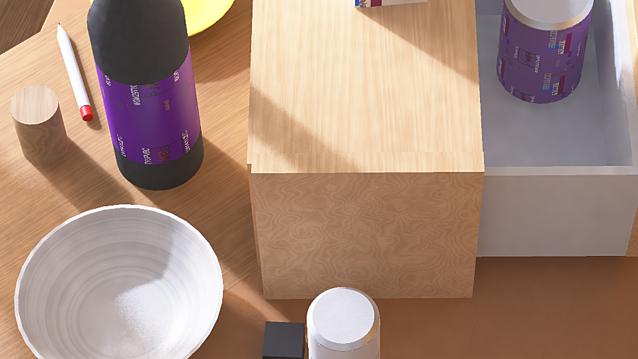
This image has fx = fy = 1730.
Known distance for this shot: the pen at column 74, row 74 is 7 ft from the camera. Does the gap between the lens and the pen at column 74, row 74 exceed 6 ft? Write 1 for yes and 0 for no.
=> 1
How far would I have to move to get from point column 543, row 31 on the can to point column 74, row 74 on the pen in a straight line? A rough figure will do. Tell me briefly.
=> It comes to 2 ft.
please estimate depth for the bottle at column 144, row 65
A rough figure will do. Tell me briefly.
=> That's 6 ft.
